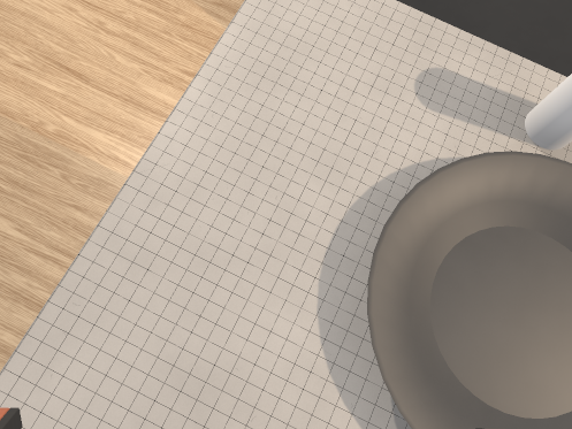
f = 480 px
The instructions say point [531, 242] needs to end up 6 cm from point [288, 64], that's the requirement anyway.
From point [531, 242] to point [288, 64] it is 19 cm.
